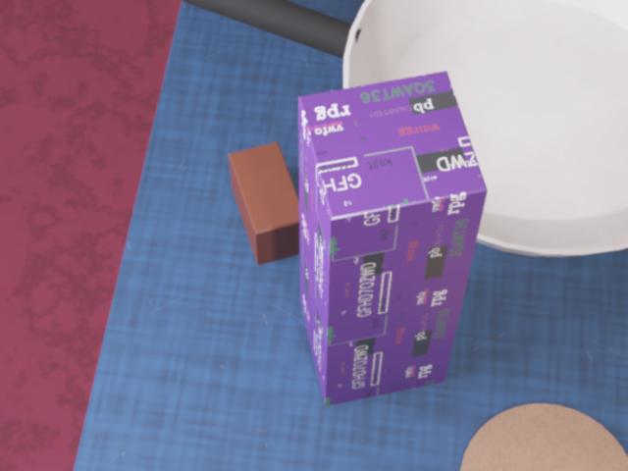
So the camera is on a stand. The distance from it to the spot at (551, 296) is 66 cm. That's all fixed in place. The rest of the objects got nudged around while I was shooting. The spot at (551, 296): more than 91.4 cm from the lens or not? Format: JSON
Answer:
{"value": false}
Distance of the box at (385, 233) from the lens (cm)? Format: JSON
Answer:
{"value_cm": 49.3}
